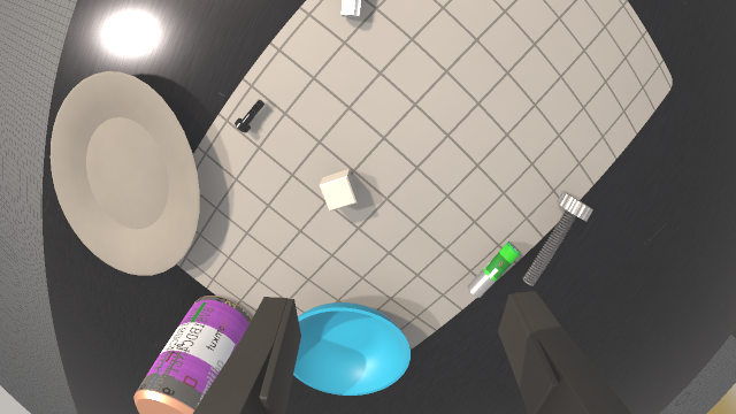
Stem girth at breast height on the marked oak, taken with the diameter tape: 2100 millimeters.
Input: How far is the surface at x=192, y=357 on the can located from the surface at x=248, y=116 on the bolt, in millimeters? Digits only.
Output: 175
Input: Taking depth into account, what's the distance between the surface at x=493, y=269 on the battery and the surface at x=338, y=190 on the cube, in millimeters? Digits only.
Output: 135
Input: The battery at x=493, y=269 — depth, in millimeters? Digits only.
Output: 246
